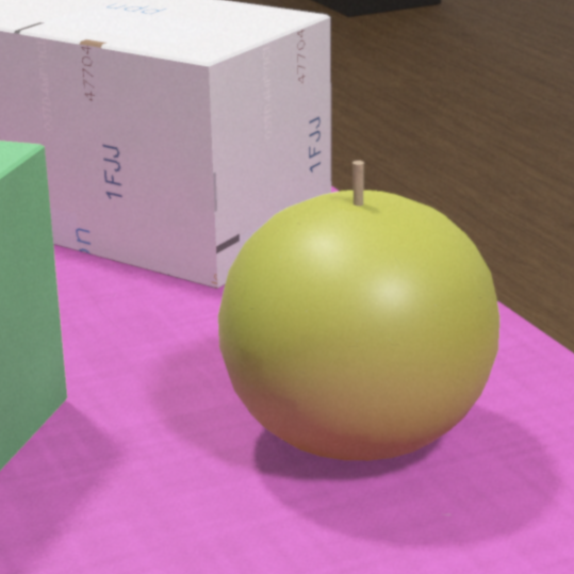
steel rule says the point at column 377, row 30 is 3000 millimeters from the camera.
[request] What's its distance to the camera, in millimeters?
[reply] 3000 millimeters
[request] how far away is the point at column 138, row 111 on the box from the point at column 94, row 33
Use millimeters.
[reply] About 28 millimeters
